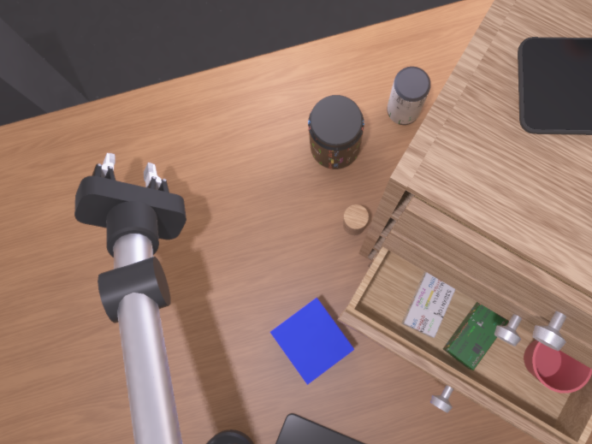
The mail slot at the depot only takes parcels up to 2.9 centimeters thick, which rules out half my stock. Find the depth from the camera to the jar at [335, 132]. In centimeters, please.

103.5 centimeters

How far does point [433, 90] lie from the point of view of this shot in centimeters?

119.3 centimeters

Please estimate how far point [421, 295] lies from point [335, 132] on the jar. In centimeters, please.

25.6 centimeters

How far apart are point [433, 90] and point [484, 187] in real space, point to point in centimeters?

66.1 centimeters

